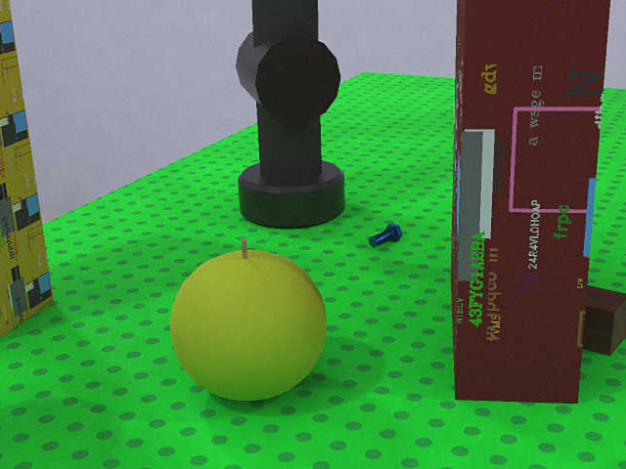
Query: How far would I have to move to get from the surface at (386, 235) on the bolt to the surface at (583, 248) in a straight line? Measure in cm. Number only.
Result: 25.4
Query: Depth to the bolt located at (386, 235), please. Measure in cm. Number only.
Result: 68.8
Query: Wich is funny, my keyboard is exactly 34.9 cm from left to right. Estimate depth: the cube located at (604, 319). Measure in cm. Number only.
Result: 51.8
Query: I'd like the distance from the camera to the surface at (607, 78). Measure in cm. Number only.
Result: 280.8
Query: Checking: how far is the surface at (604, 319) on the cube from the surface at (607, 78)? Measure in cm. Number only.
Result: 246.3
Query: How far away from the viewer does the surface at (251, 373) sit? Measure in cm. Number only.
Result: 45.7
